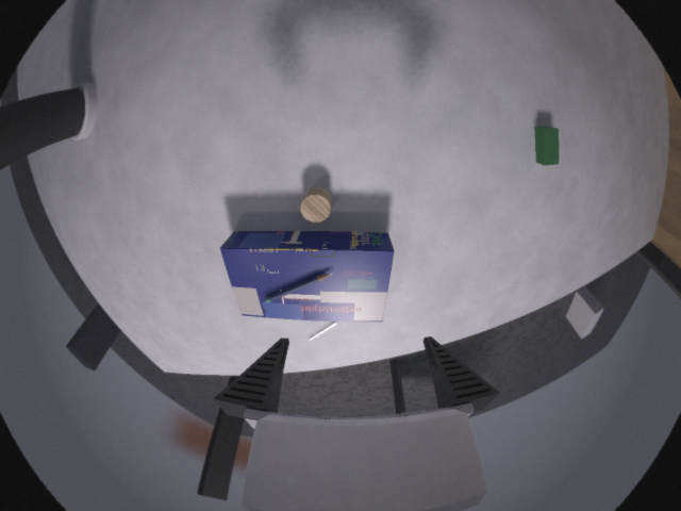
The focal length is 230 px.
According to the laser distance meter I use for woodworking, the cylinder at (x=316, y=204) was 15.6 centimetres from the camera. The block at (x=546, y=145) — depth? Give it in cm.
12.1 centimetres.
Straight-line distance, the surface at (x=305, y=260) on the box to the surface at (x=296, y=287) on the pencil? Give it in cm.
2.4 centimetres.
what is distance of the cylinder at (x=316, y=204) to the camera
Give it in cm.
15.6 centimetres.
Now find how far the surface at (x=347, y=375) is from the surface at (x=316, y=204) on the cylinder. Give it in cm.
150.6 centimetres.
